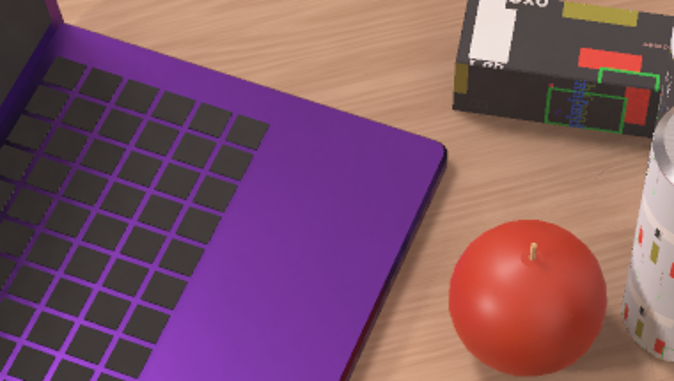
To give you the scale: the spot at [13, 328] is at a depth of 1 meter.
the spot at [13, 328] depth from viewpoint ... 1 meter
